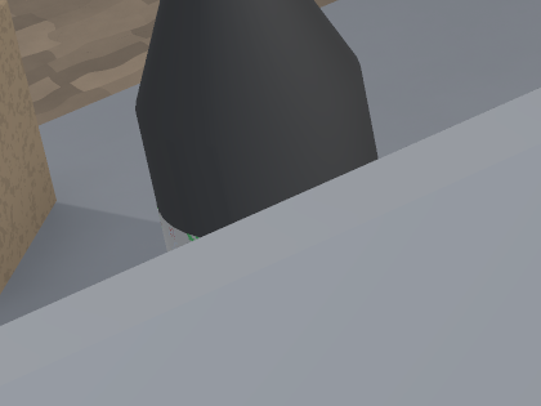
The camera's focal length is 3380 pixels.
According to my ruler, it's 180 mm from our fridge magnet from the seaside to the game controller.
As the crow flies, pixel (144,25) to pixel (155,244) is 2061 mm.
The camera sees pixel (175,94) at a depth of 1093 mm.
